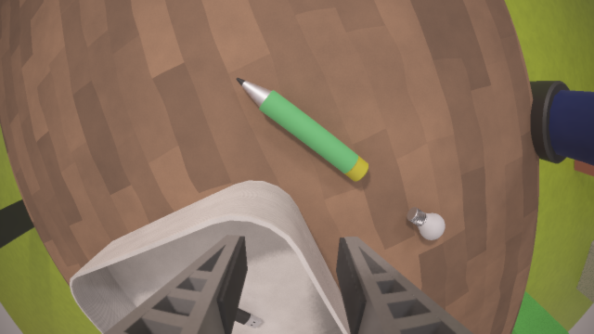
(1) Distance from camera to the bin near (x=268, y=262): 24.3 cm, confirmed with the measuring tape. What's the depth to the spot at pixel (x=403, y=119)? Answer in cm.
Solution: 21.7 cm
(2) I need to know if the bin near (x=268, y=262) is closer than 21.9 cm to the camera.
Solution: no
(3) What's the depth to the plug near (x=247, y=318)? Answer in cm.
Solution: 25.1 cm
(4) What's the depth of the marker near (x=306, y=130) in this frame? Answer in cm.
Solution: 19.7 cm
